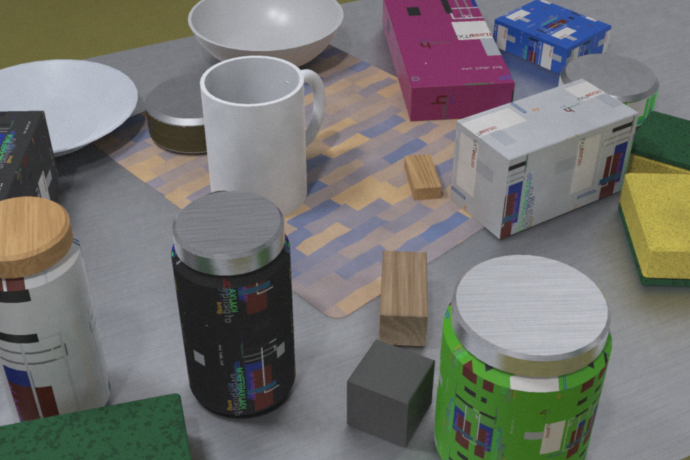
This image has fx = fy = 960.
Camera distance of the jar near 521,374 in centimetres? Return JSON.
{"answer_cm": 47.3}
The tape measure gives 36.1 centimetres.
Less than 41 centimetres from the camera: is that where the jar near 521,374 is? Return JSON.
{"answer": true}
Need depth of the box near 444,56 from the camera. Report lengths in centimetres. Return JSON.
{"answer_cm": 66.6}
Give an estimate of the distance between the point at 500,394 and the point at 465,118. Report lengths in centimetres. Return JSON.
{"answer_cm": 21.9}
